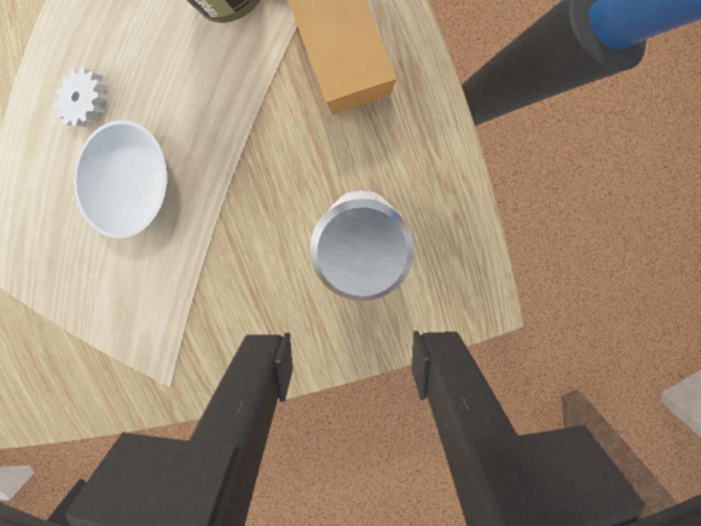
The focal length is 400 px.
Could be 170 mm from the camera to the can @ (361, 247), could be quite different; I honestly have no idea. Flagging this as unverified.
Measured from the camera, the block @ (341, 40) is 243 mm away.
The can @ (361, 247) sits 197 mm from the camera.
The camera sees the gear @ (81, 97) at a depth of 288 mm.
